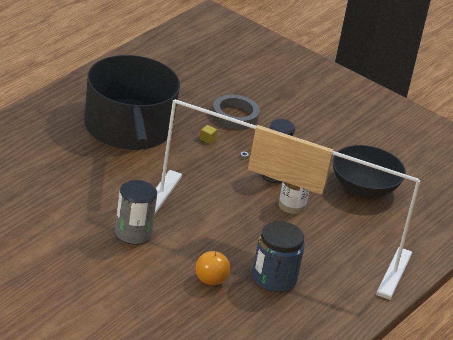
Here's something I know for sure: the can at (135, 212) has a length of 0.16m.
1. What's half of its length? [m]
Going by the figure you gave, it's 0.08m.
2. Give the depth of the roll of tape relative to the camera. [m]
4.52m from the camera.
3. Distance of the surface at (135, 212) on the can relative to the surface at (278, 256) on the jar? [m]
I get 0.37m.
